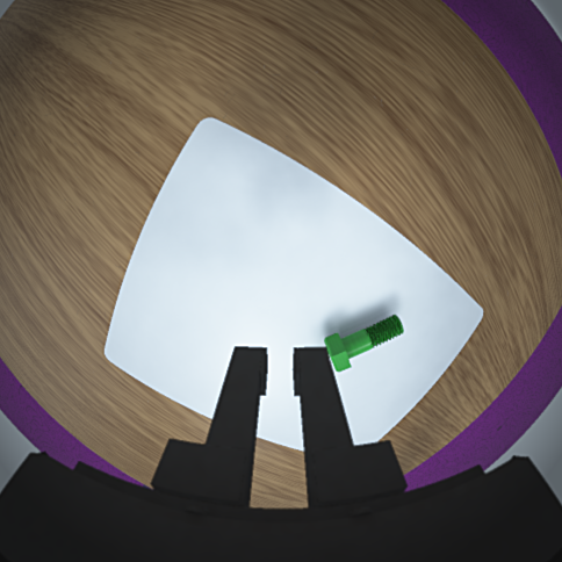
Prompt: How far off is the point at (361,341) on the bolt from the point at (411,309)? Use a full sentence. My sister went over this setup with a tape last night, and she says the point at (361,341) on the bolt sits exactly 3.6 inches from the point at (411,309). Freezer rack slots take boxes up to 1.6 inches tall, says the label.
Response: The point at (361,341) on the bolt and the point at (411,309) are 3.6 inches apart.

